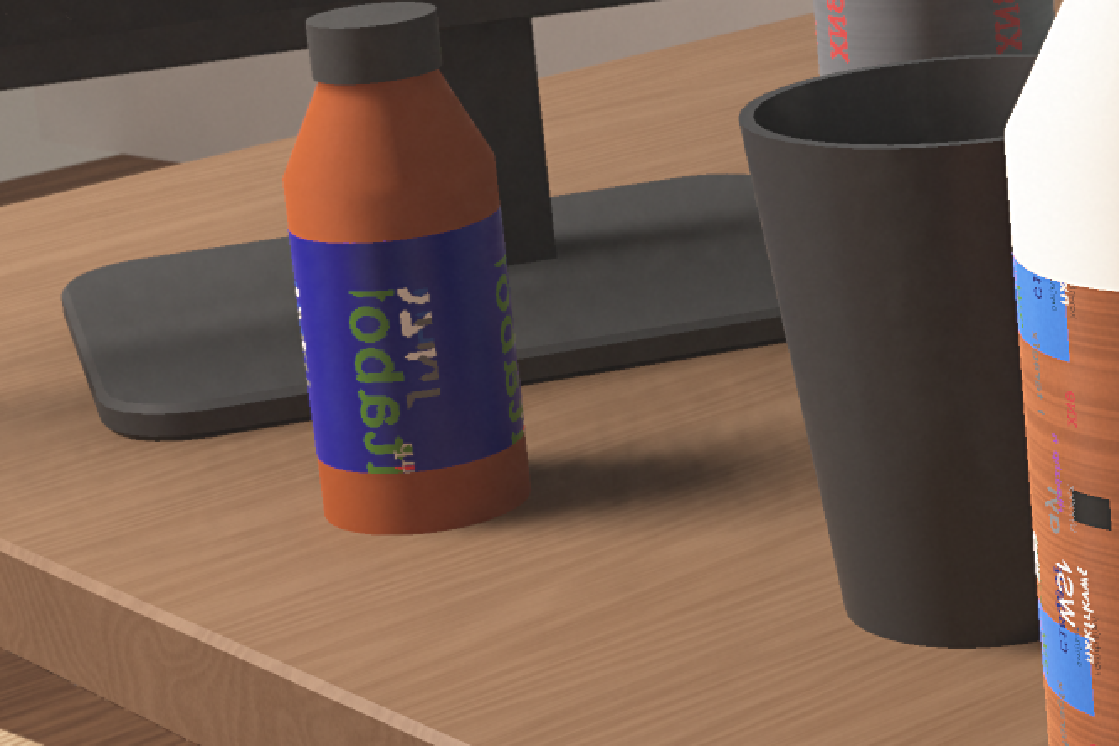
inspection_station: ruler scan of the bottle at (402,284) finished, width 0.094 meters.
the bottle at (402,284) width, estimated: 0.094 meters
